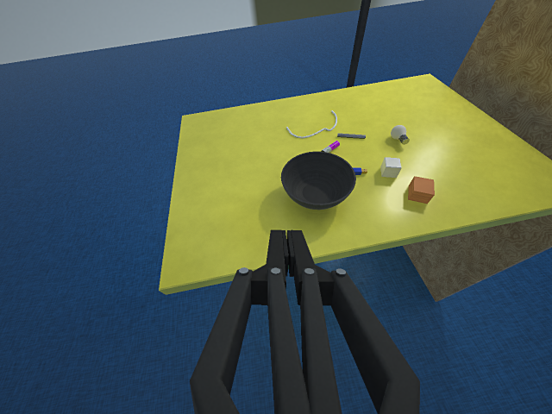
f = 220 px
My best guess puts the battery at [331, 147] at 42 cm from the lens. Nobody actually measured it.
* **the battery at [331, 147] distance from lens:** 52 cm
